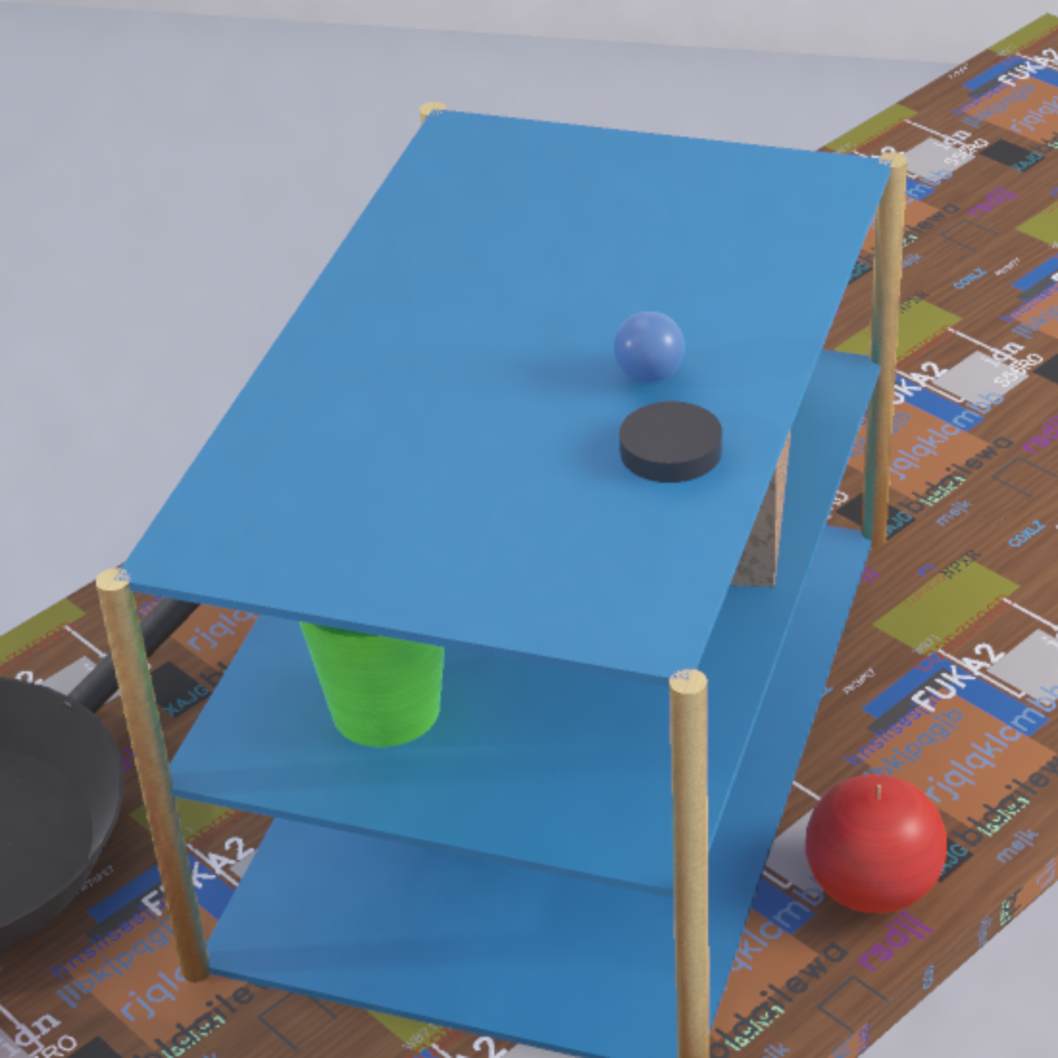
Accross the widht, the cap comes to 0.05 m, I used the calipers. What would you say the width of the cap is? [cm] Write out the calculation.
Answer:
Real span = 5.0 cm (your figure)
Answer: 5.0 cm
